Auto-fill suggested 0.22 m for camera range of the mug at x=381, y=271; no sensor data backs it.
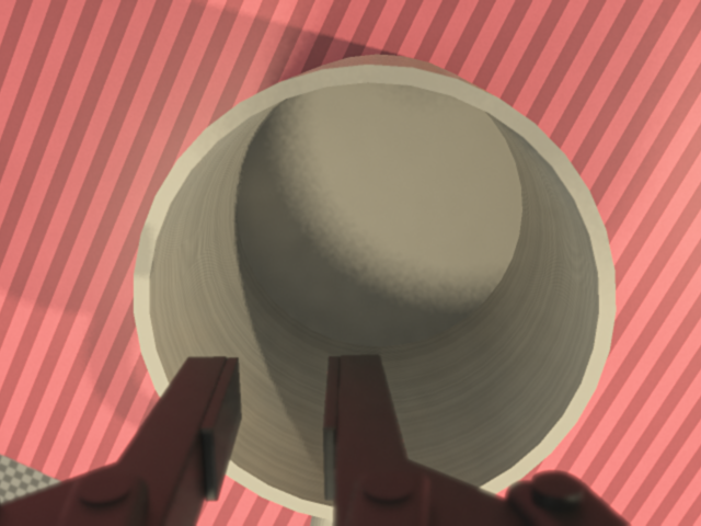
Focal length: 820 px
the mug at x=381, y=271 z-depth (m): 0.244
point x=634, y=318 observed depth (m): 0.248
